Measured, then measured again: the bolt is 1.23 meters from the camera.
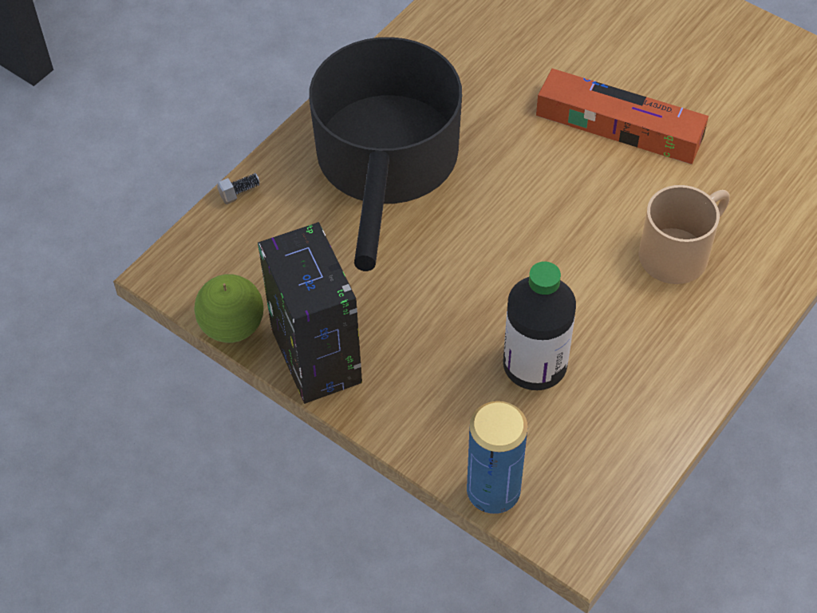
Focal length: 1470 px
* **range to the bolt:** 1.23 meters
